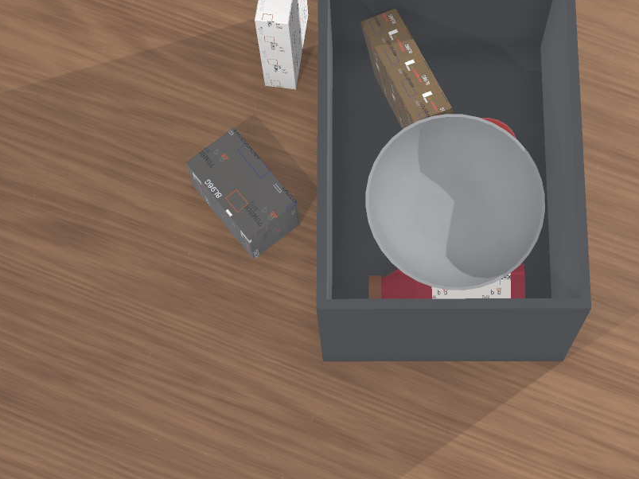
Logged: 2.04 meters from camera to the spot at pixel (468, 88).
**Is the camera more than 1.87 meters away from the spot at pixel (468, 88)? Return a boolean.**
True

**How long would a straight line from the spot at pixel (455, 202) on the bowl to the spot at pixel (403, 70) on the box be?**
Straight line: 0.18 meters.

